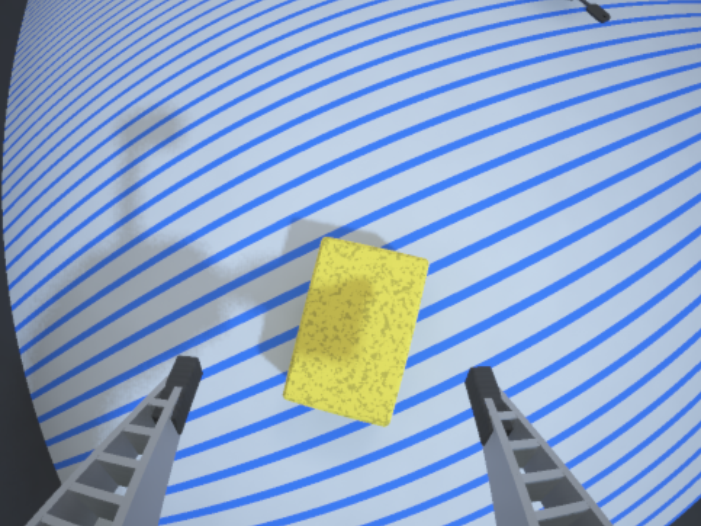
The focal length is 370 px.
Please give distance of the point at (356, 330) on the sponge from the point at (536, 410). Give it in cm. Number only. 12.5
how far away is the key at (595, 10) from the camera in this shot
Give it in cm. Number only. 24.5
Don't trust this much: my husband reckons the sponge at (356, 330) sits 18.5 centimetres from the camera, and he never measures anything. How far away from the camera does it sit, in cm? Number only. 17.7
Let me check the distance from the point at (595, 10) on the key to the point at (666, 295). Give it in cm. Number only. 26.4
